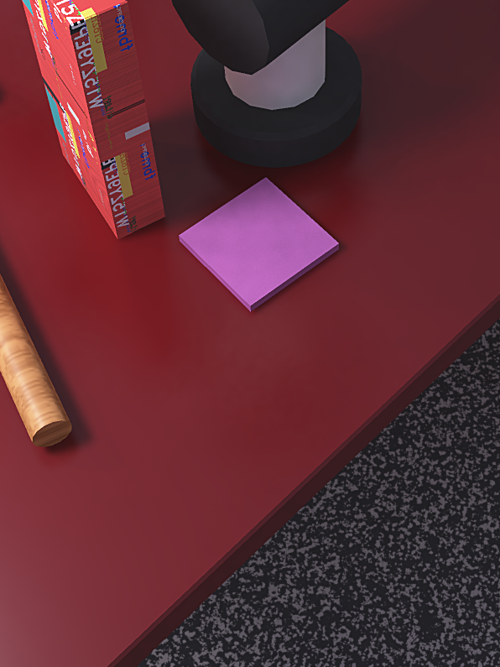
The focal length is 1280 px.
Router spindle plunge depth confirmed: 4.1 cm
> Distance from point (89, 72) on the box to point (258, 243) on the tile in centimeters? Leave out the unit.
17.3
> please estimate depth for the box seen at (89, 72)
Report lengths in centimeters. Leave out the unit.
72
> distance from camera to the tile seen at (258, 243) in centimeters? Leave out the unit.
83.3
